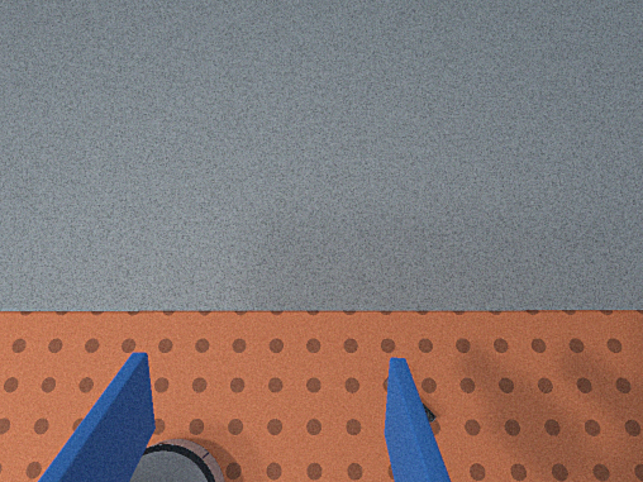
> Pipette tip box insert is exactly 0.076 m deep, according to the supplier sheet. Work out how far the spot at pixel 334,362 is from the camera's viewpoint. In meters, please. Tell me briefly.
I'd estimate 0.368 m.
